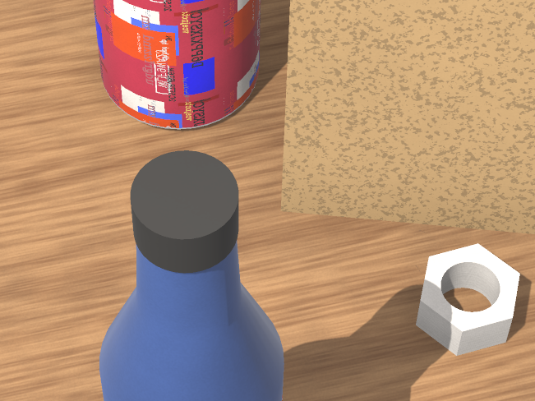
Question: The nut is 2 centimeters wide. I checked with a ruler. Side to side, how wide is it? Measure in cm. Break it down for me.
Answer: Real size: about 2.0 cm (as stated)
No estimate is needed, so the answer is 2.0 cm.
